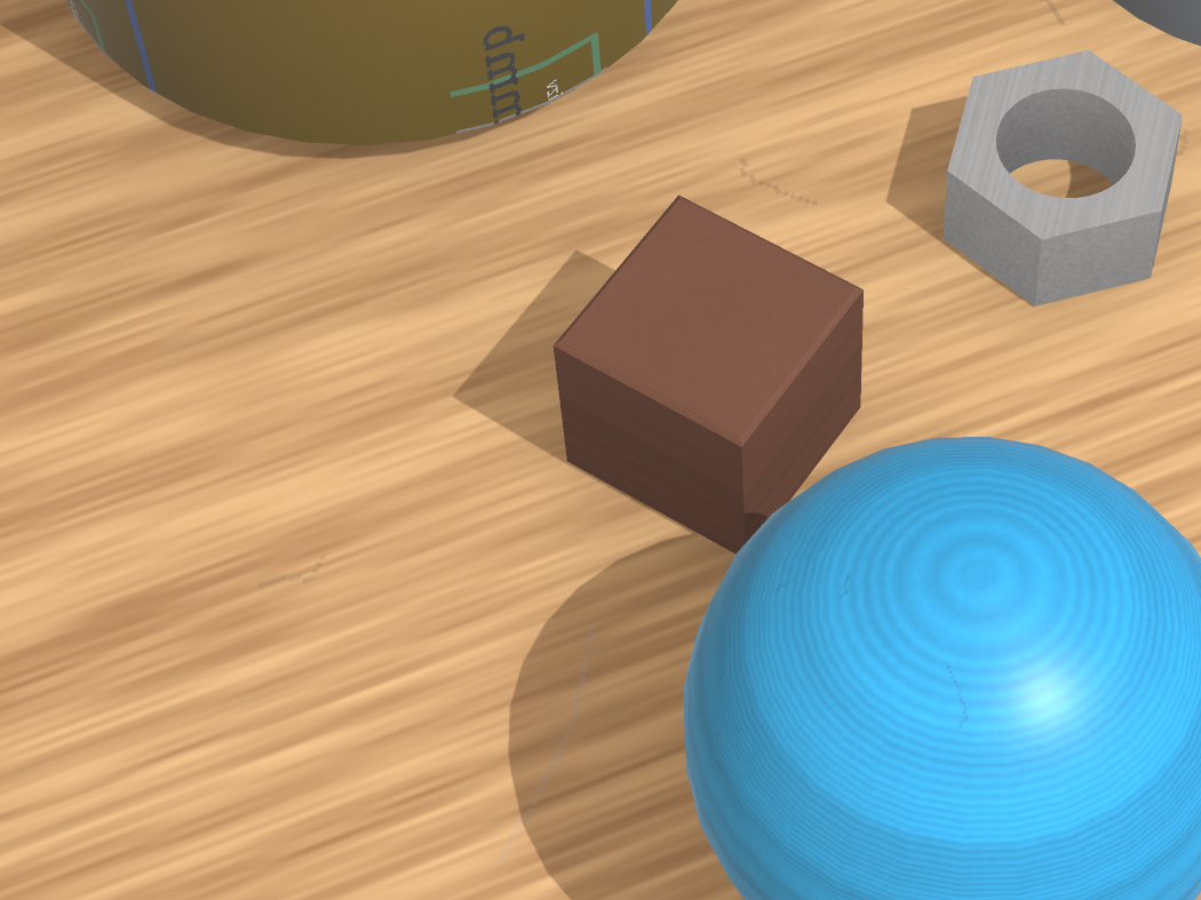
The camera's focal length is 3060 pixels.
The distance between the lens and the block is 33.3cm.
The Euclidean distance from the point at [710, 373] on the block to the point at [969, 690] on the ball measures 6.8cm.
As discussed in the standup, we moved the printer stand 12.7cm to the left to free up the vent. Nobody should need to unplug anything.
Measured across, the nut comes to 2.6cm.
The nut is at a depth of 37.5cm.
